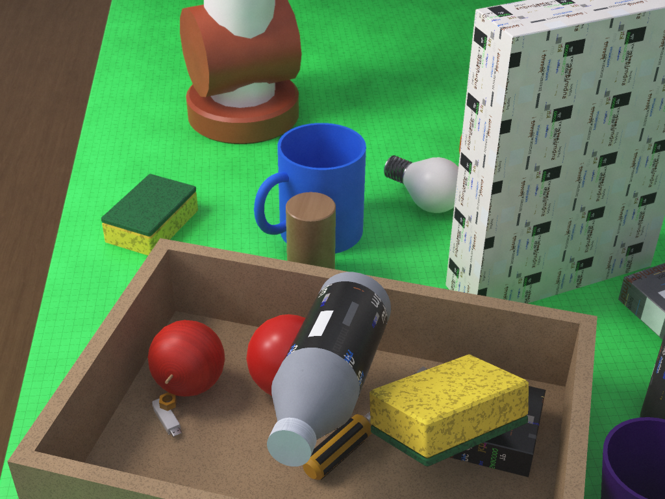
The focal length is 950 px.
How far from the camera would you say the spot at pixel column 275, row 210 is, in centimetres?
Roughly 100.6 centimeters.
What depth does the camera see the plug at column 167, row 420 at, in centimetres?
That's 76 centimeters.
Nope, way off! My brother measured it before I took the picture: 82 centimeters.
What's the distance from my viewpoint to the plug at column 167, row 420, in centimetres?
The stated value is 82 centimeters.
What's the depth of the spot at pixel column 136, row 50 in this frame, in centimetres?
140.1 centimeters.
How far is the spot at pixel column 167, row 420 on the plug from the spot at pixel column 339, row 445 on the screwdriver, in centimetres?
I get 15.4 centimeters.
